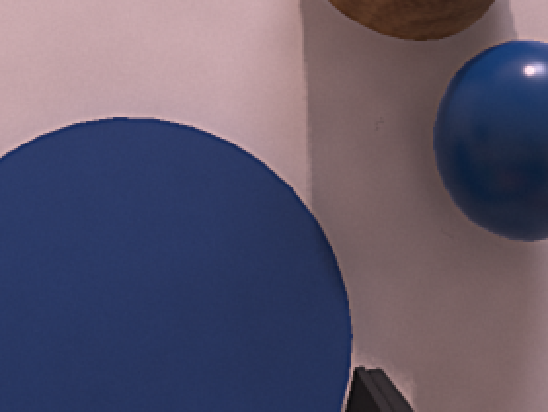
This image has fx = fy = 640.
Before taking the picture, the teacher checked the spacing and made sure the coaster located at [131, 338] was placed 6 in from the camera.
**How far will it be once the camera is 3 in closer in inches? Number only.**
3

